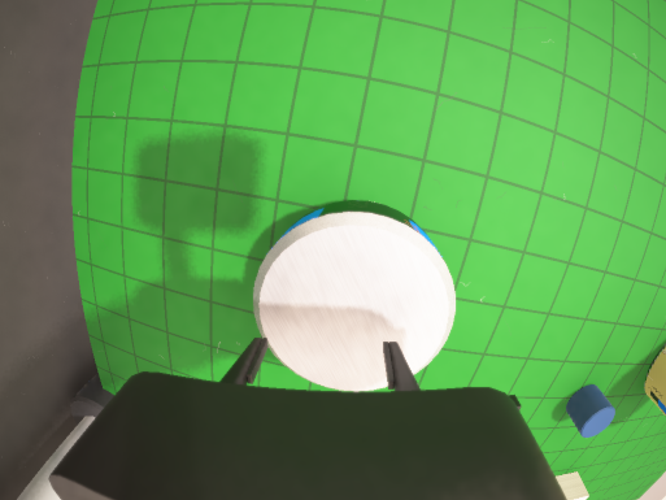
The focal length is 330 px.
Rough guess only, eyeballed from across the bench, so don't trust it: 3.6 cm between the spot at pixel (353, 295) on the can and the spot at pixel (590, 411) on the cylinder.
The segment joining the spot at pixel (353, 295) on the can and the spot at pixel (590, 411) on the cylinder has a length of 18.6 cm.
